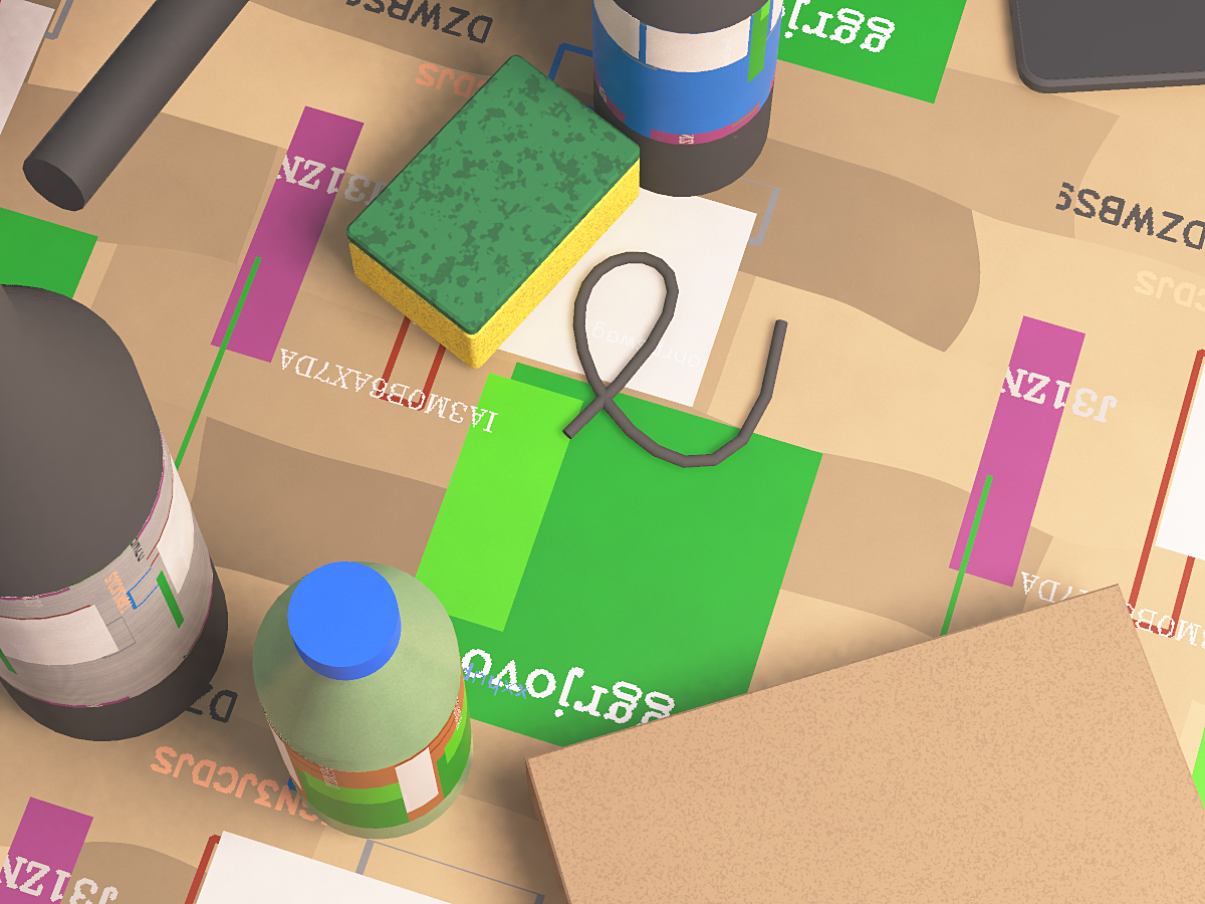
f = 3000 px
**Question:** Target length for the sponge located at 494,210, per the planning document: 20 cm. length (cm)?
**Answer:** 9.1 cm.

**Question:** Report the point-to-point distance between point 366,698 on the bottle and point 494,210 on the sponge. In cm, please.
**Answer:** 20.6 cm.

